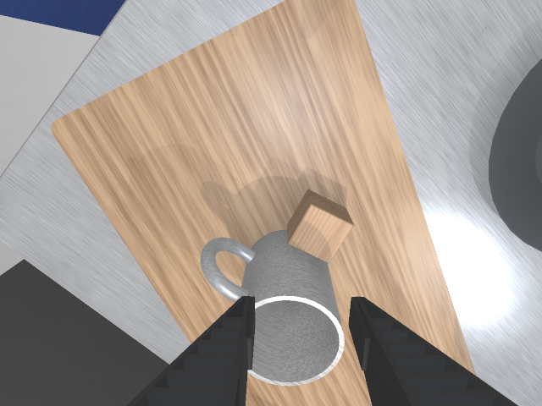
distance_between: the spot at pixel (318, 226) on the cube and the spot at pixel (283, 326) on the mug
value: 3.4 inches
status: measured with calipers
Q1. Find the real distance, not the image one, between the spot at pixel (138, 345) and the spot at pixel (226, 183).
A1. About 22.3 inches

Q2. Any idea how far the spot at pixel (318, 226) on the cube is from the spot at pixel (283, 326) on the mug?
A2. 3.4 inches

